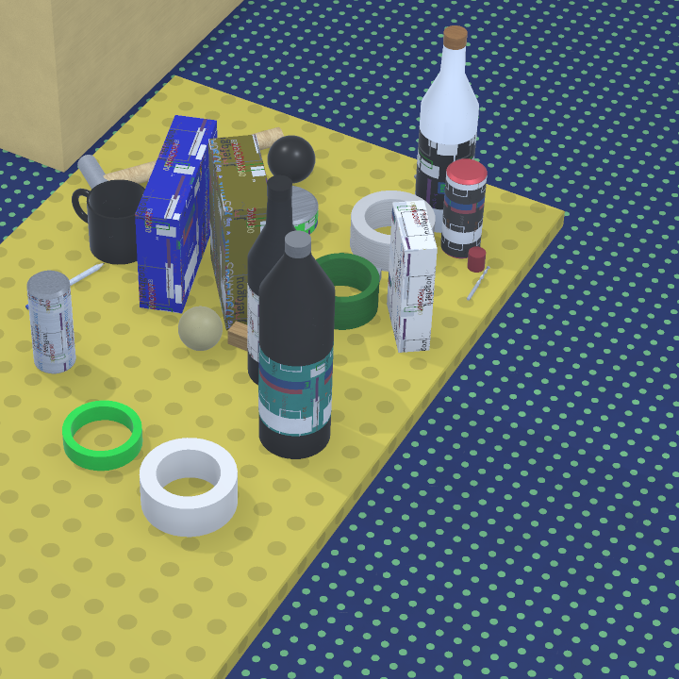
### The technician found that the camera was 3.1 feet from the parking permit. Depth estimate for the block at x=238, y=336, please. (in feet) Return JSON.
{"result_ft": 8.9}

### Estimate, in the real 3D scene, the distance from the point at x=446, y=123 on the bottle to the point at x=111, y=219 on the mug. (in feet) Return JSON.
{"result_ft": 1.5}

